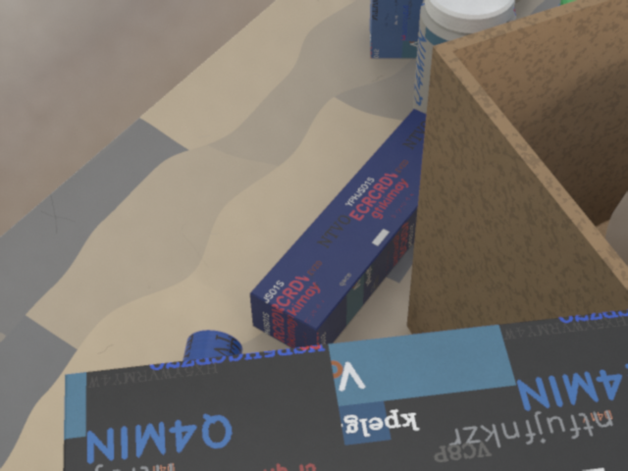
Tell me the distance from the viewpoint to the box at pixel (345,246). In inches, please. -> 25.7
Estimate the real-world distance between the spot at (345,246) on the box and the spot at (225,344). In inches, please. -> 3.8
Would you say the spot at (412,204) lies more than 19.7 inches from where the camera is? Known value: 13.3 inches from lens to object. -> No.
